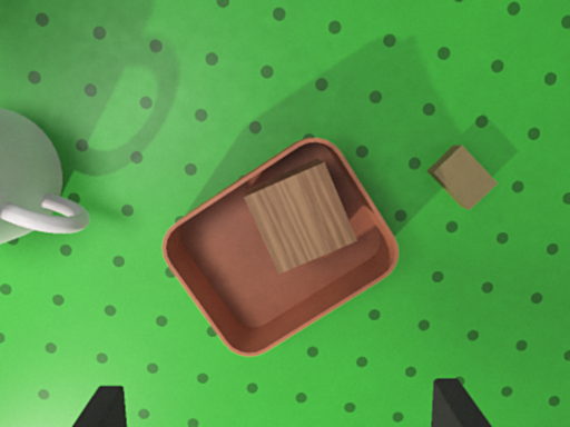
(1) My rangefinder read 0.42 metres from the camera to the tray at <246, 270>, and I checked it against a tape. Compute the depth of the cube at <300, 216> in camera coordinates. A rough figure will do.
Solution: 0.35 metres.
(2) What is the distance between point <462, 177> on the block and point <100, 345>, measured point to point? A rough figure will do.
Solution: Straight line: 0.36 metres.
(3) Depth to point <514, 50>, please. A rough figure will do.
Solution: The depth is 0.4 metres.
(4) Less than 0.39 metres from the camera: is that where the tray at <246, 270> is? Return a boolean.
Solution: false
